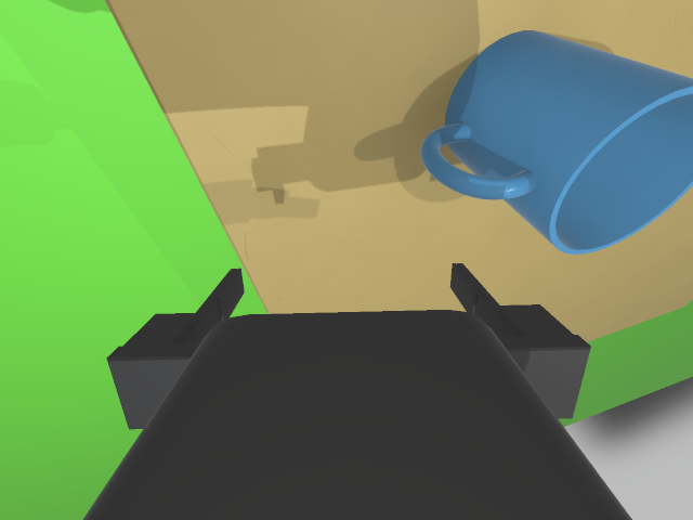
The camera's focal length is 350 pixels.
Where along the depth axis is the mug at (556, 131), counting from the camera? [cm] 14.7 cm
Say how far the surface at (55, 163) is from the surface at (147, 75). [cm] 82.6 cm
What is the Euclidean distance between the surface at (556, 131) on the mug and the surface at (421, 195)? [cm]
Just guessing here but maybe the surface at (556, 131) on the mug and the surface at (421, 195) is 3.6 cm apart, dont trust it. 11.2 cm
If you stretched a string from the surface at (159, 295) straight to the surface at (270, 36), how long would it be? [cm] 109.9 cm
